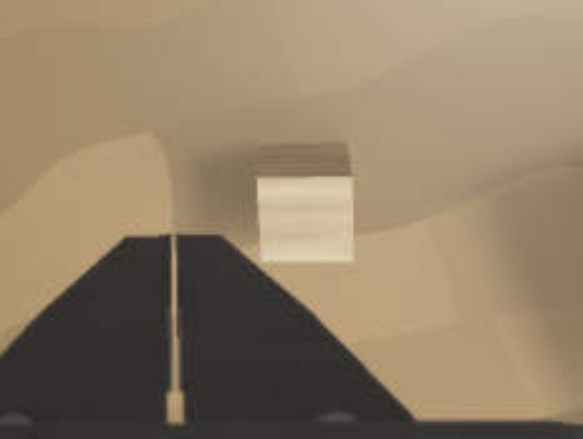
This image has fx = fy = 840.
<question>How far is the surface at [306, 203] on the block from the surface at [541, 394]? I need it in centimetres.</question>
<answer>12.1 cm</answer>
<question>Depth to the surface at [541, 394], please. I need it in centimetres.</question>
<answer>32.1 cm</answer>
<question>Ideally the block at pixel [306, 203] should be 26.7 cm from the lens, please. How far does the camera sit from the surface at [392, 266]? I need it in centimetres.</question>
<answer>30 cm</answer>
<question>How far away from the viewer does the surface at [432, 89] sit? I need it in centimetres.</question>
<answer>27.2 cm</answer>
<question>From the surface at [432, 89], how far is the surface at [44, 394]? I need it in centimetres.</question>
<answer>19.4 cm</answer>
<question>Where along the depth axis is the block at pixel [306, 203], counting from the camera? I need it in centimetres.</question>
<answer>25.9 cm</answer>
